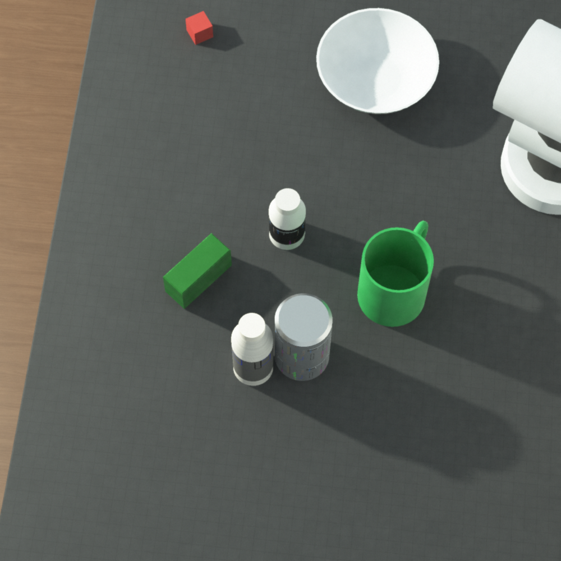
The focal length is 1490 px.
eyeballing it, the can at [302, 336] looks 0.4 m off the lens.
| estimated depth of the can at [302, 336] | 1.7 m |
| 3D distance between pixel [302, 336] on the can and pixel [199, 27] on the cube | 0.5 m |
